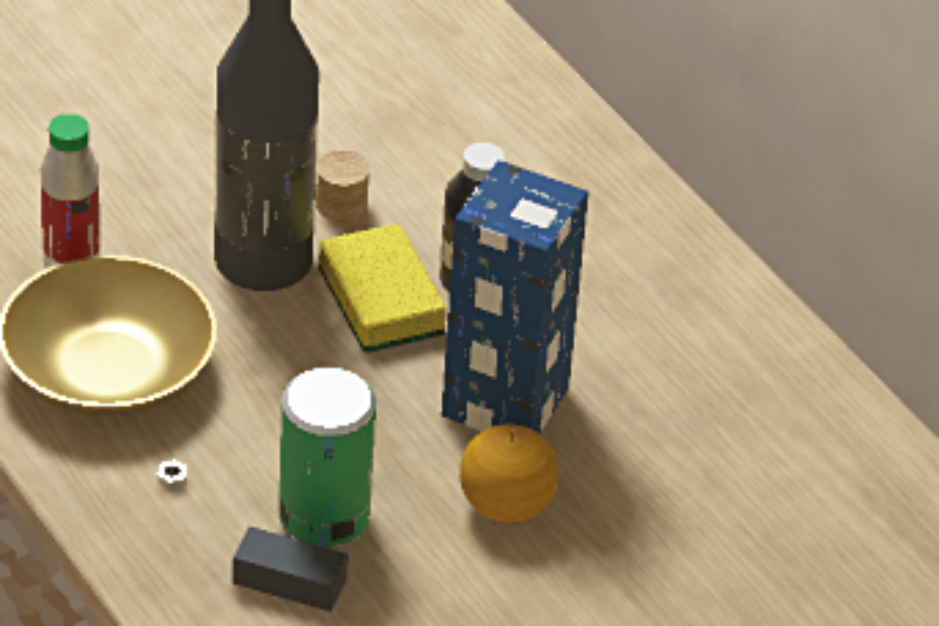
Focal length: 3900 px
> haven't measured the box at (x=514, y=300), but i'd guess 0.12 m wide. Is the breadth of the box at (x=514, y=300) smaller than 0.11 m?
Yep
